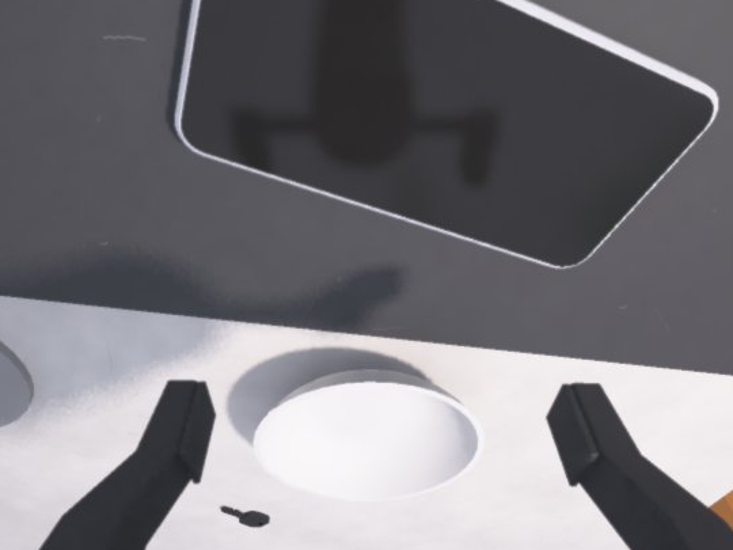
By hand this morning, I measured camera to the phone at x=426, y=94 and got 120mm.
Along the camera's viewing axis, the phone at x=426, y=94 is 120mm out.
